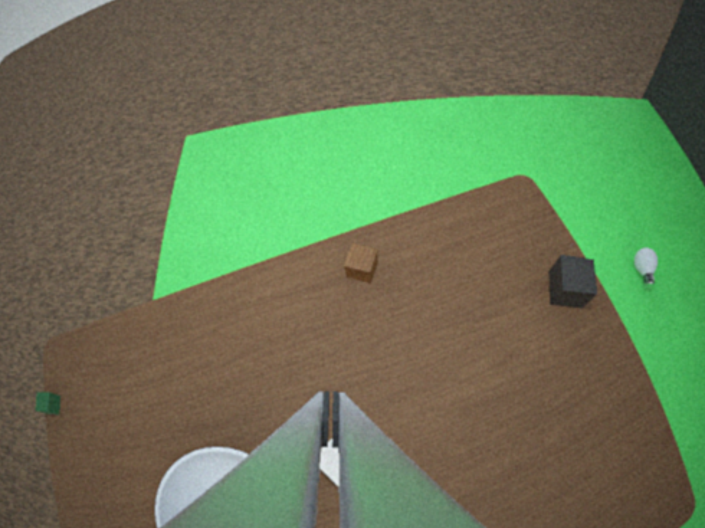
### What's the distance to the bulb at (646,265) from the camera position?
Roughly 31.2 cm.

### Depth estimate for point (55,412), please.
Roughly 30 cm.

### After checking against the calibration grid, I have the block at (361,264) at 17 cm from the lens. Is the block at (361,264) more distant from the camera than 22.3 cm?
No.

